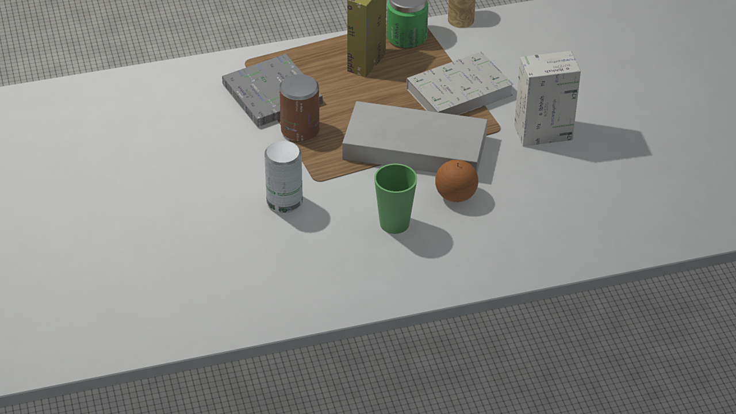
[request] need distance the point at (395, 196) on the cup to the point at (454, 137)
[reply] approximately 0.26 m
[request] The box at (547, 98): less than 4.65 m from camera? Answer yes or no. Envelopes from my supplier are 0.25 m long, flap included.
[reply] yes
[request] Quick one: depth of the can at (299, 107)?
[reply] approximately 3.19 m
